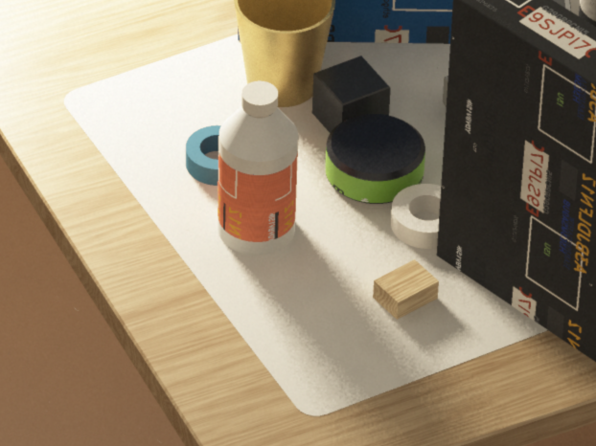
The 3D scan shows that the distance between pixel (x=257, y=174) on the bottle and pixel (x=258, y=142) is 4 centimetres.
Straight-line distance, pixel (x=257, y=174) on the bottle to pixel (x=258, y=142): 4 centimetres.
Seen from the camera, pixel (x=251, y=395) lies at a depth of 494 centimetres.
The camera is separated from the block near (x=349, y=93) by 521 centimetres.
